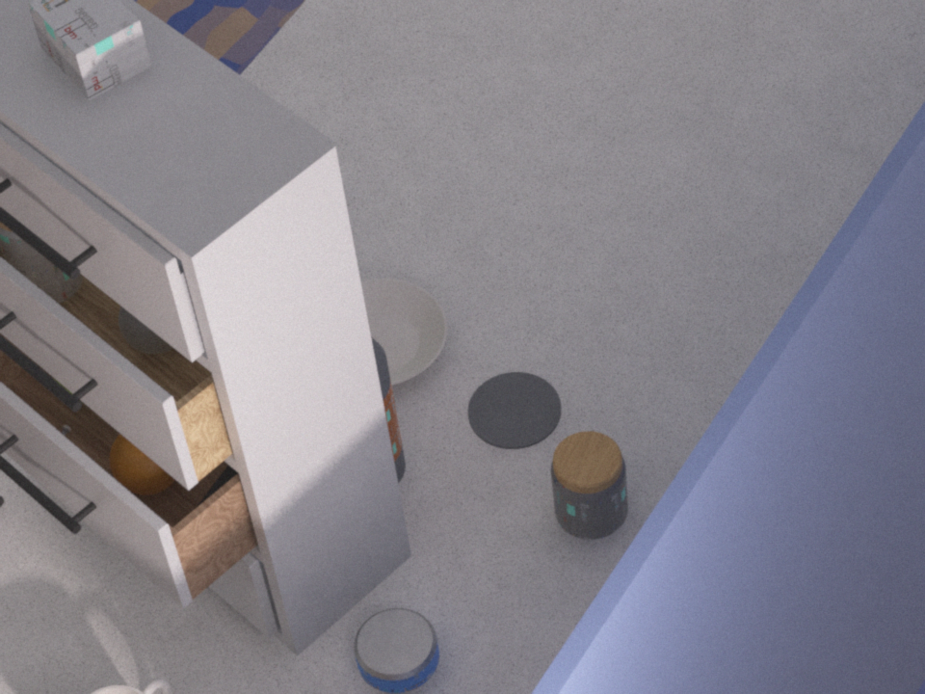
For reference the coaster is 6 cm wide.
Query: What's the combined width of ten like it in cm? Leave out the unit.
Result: 60
